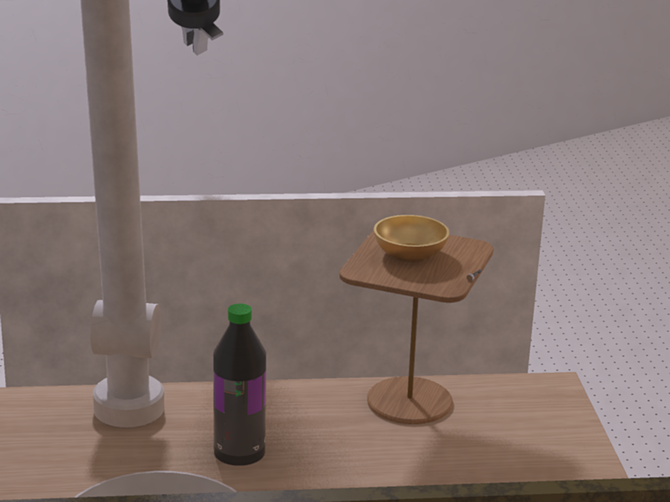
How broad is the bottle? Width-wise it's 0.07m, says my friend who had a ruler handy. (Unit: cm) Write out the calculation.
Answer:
Actual size ~ 7.0 cm (your figure)
No estimate is needed, so the answer is 7.0 cm.
